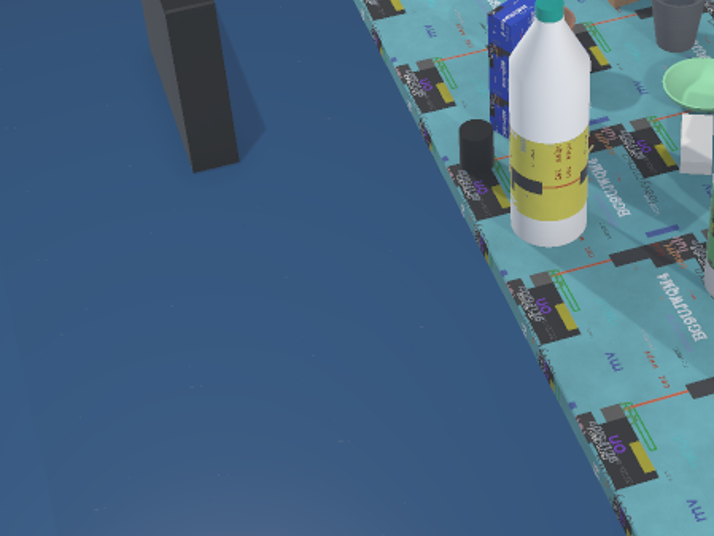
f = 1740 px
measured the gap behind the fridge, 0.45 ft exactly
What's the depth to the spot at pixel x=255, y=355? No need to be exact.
approximately 10 ft
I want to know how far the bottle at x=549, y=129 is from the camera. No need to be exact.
approximately 6 ft
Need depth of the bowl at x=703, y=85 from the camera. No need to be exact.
approximately 7 ft
